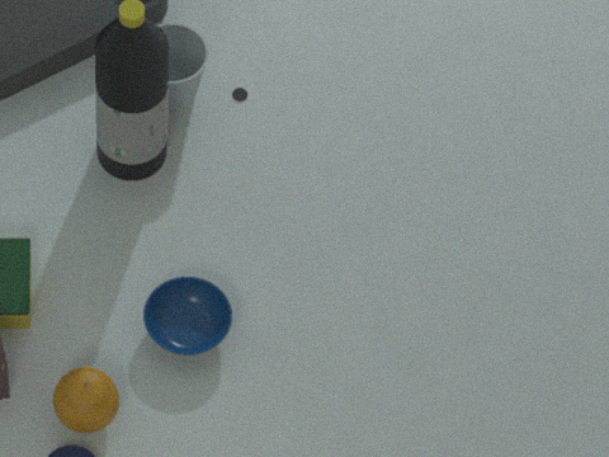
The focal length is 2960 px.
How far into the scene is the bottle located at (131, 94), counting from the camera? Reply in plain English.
Close to 3.52 metres.
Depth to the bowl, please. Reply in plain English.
The bowl sits about 3.58 metres away.
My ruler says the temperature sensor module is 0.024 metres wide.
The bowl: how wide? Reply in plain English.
0.11 metres, roughly.
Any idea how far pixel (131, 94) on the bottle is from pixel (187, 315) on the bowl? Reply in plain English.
Just about 0.28 metres.
